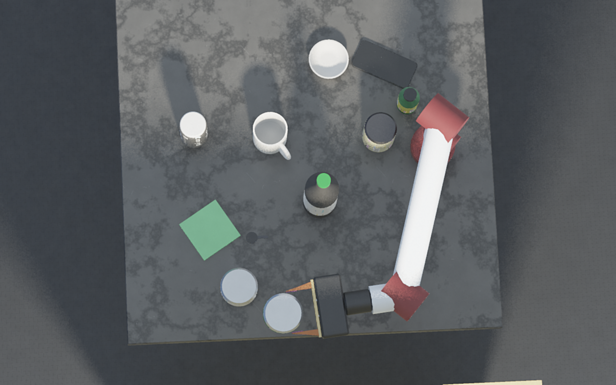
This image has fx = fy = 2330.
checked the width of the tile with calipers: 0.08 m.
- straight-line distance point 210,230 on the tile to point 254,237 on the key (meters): 0.08
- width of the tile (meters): 0.08
